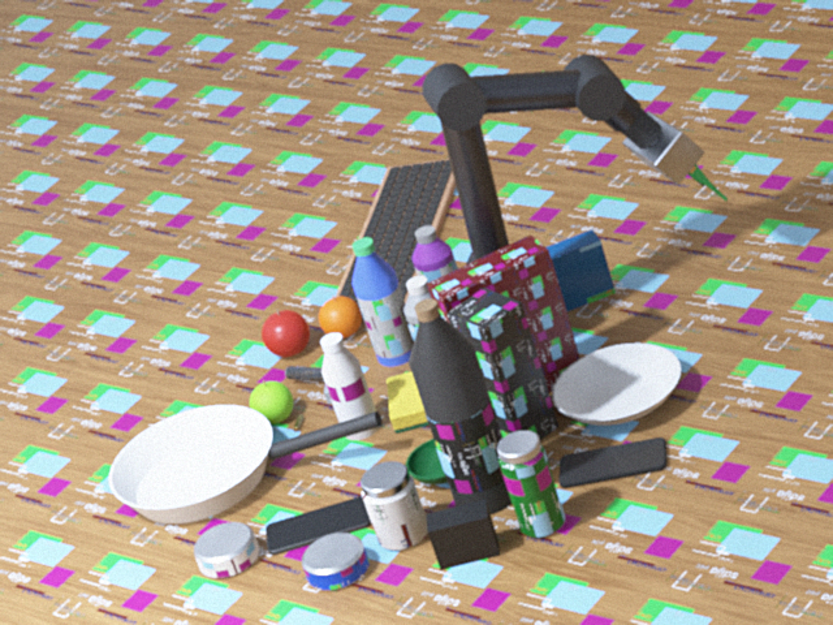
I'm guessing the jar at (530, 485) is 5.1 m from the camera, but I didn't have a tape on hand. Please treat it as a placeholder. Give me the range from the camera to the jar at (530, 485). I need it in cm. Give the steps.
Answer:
Physical span ≈ 5.7 cm
Endpoints: (509, 491), (551, 477)
Span in the image = sqrt((551 - 509)^2 + (491 - 477)^2) = 44 px
Focal length ≈ 2860 px
Depth = focal length * physical span / span in the image = 2860 * 5.7 / 44 = 370.5 cm
